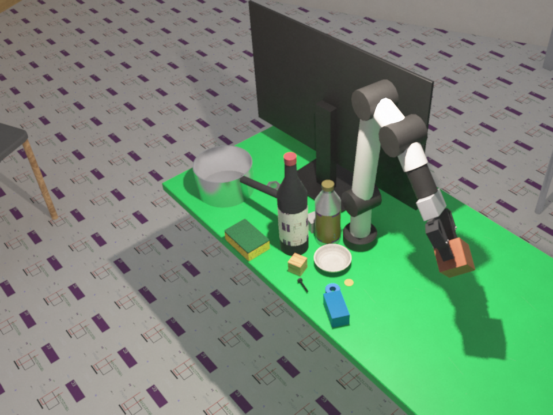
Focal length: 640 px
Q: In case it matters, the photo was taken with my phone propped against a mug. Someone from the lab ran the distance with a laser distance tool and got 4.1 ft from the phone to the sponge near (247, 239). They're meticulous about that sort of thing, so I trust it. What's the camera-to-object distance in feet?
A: 4.1
